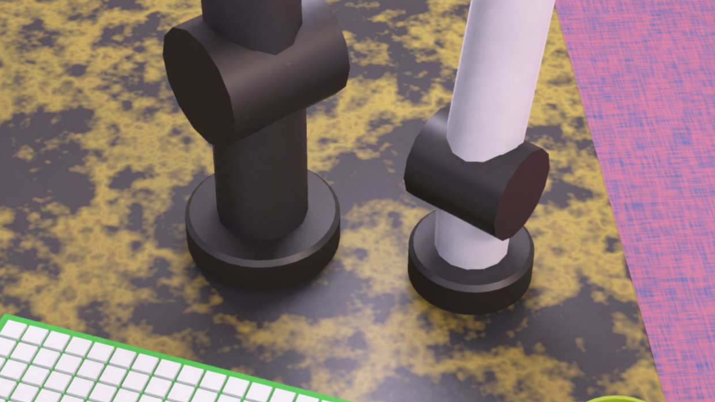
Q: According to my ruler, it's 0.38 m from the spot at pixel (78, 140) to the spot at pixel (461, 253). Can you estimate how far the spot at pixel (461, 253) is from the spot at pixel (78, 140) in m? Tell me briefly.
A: The distance from the spot at pixel (78, 140) to the spot at pixel (461, 253) is 0.38 m.
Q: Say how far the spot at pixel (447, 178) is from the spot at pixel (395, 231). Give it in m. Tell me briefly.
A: Between the spot at pixel (447, 178) and the spot at pixel (395, 231), the distance is 0.15 m.
